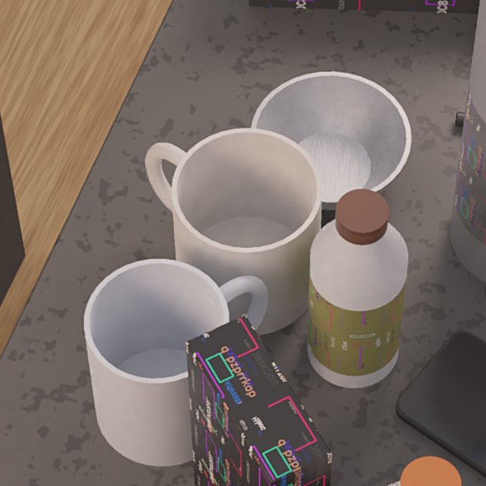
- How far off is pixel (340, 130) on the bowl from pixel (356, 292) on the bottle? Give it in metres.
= 0.22
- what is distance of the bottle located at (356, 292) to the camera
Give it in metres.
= 1.21
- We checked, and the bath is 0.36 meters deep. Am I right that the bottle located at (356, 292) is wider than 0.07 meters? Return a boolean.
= False
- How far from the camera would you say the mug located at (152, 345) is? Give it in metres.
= 1.31
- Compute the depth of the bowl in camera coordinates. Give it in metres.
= 1.41
